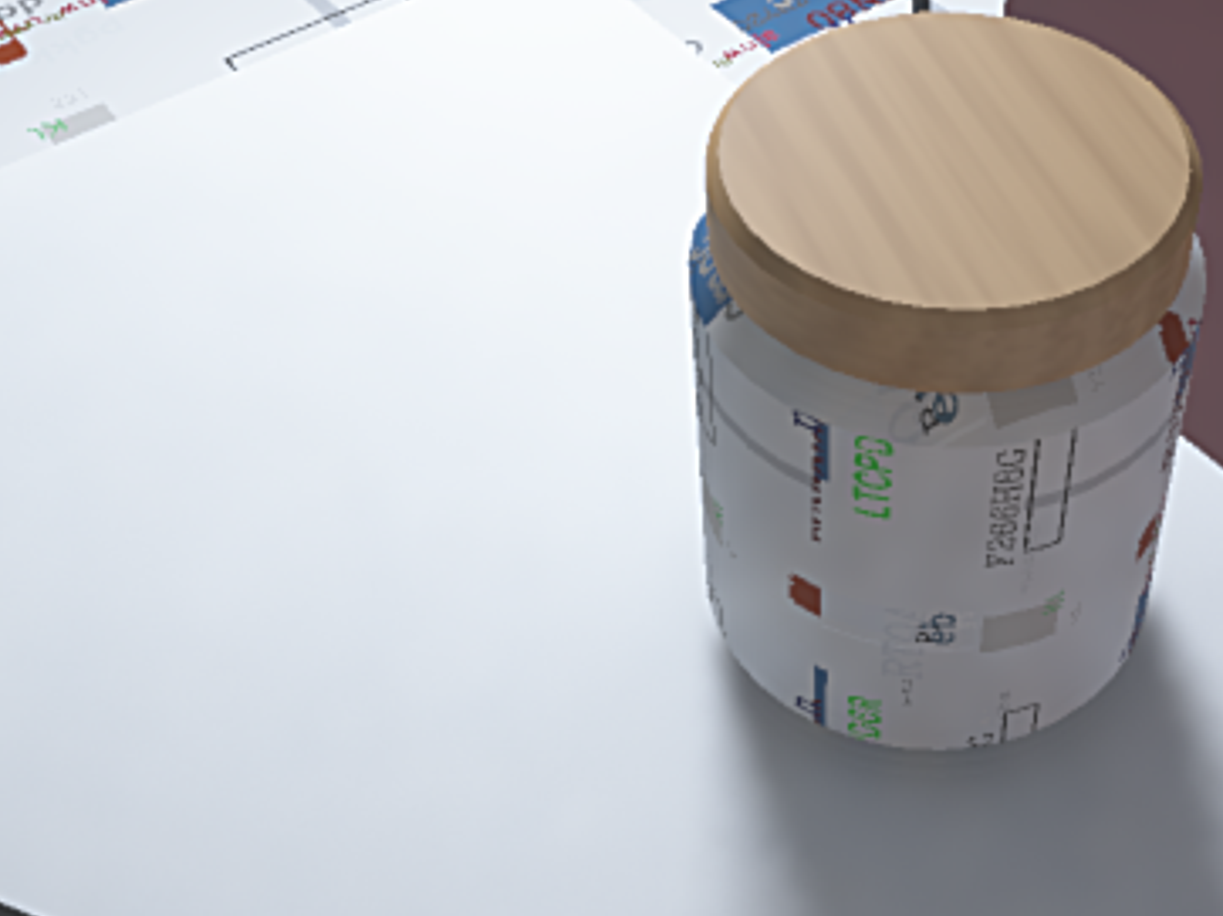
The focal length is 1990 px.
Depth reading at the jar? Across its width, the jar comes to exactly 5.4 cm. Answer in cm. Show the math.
Physical size = 5.4 cm (given)
Endpoints: (697, 380), (1187, 380)
Apparent size = 1187 - 697 = 490 px
Depth = focal length * physical size / apparent size = 1990 * 5.4 / 490 = 21.9 cm
